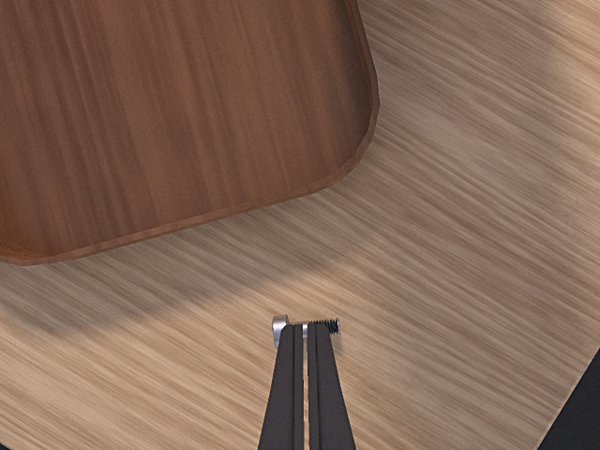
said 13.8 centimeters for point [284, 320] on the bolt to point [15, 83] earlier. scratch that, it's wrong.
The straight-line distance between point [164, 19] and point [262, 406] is 13.8 centimeters.
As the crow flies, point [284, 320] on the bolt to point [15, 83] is 12.5 centimeters.
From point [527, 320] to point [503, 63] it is 8.7 centimeters.
